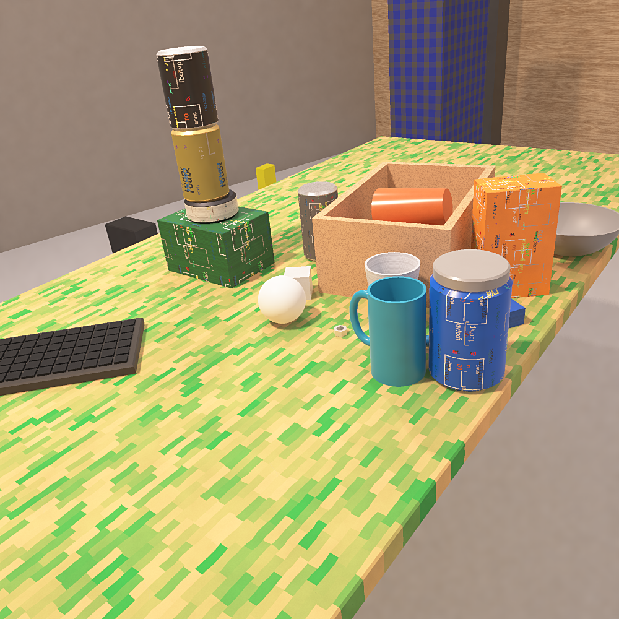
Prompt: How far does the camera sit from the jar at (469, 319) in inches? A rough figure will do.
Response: roughly 24 inches

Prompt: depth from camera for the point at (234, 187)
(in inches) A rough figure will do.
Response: roughly 170 inches

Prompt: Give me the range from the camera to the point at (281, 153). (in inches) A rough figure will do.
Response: roughly 179 inches

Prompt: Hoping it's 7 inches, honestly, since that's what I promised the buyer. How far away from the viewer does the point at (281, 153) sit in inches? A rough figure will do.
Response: roughly 179 inches

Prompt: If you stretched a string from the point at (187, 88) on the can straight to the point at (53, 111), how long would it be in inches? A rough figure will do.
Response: roughly 120 inches

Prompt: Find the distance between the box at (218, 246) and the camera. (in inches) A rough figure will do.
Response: roughly 36 inches

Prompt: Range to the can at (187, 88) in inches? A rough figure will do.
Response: roughly 33 inches

